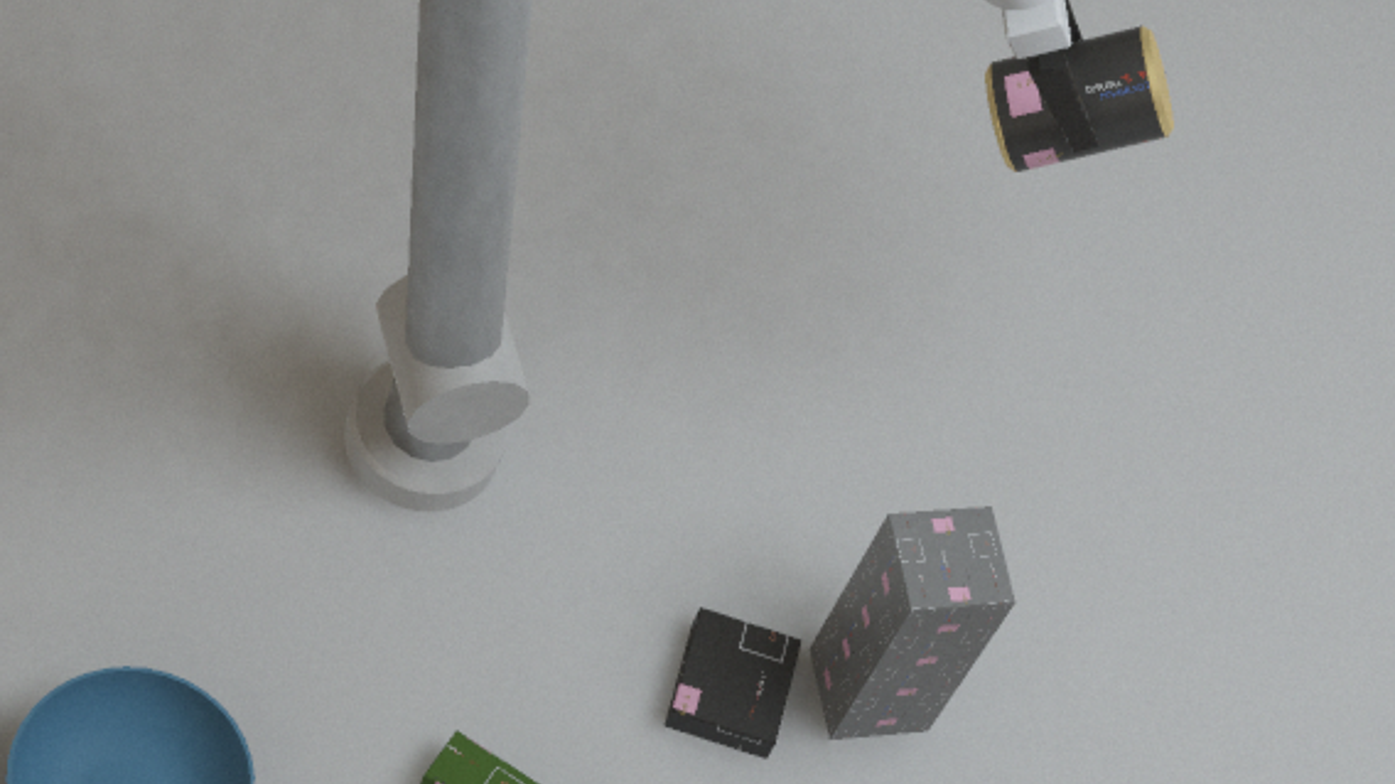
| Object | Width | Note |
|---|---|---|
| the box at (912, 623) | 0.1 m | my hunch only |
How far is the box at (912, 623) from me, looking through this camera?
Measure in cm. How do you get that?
Physical size ~ 10.0 cm
Edges: (848, 585), (974, 661)
Size in the image = sqrt((974 - 848)**2 + (661 - 585)**2) = 147 px
Focal length ~ 3740 px
Depth = focal length * physical size / size in the image = 3740 * 10.0 / 147 = 254.4 cm
